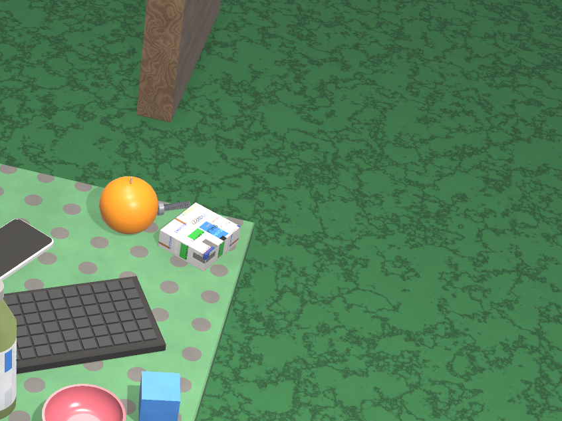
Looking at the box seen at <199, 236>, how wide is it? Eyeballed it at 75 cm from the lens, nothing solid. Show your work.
Distance from the camera: about 160.3 cm
Opposite edges: (171, 220), (226, 251)
Size in the image = sqrt((226 - 171)^2 + (251 - 220)^2) = 63 px
Focal length: about 1180 px
Actual size = distance from the camera * size in the image / focal length = 160.3 * 63 / 1180 = 8.6 cm
